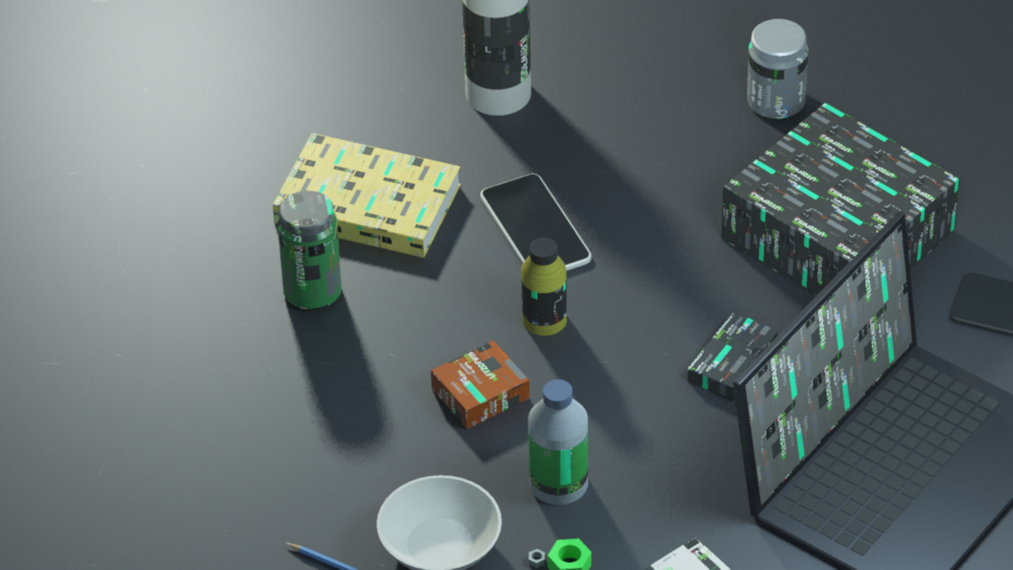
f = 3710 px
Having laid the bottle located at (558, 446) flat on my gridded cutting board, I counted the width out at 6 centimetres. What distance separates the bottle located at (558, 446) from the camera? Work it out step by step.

Real size = 6.0 cm (as stated)
Endpoints: (529, 442), (587, 442)
Size in pixels = 587 - 529 = 58 px
Distance = focal length * real size / size in pixels = 3710 * 6.0 / 58 = 383.8 cm
